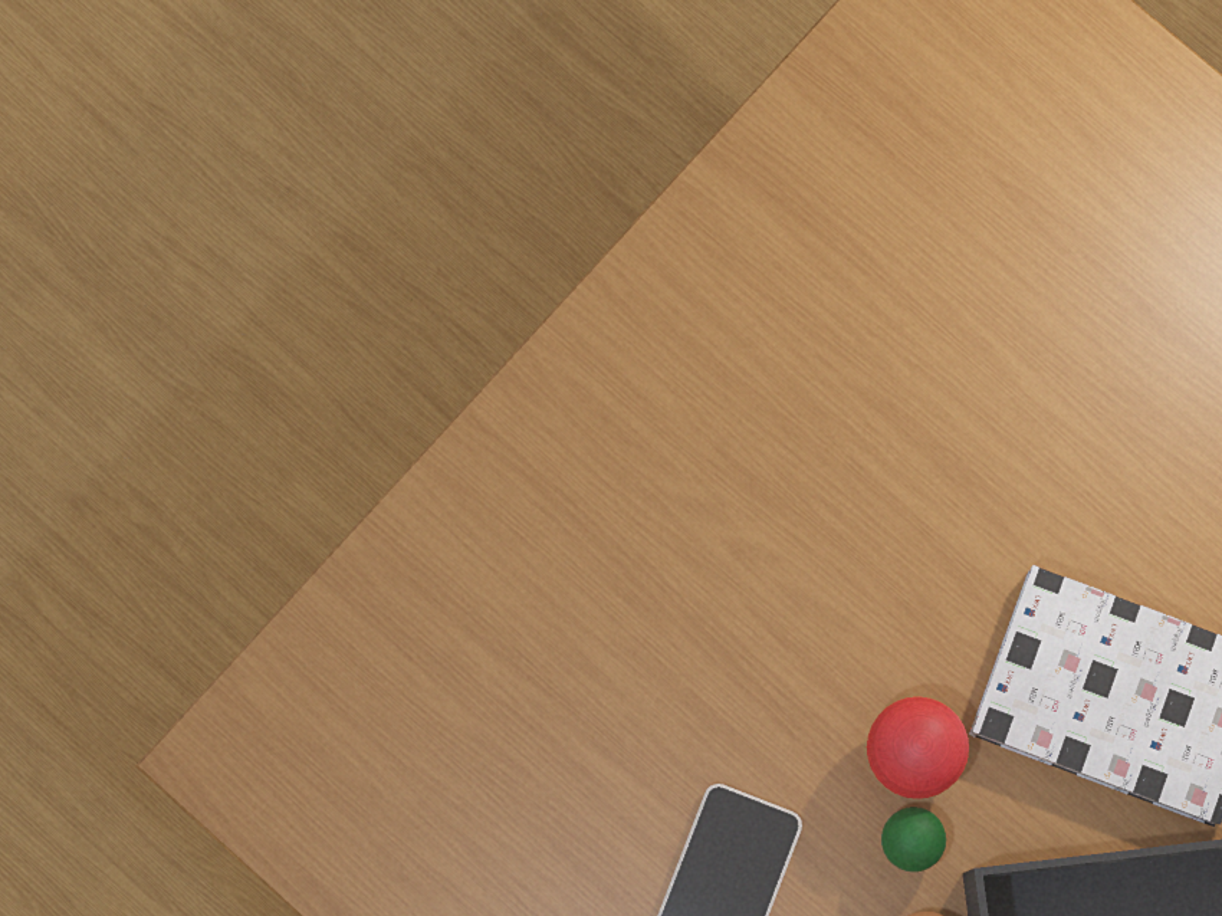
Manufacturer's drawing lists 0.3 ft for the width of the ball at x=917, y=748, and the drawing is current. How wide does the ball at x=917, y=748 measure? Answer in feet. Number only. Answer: 0.3
